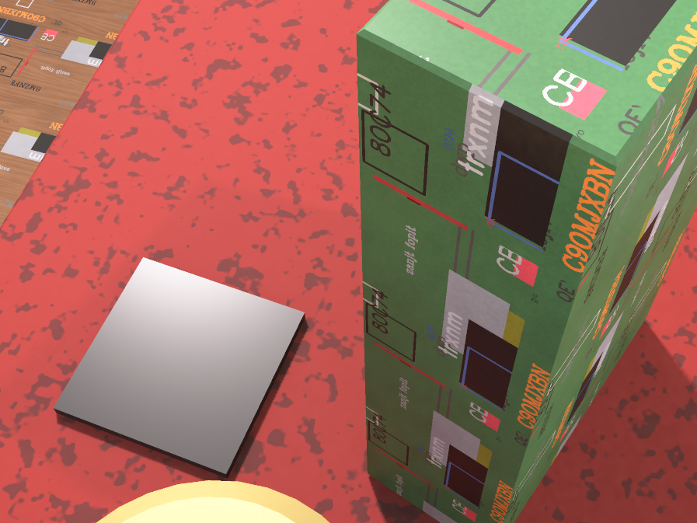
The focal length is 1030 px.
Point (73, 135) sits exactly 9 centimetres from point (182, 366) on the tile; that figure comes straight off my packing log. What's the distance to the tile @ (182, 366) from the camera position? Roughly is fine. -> 27 centimetres
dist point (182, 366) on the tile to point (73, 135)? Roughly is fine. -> 9 centimetres
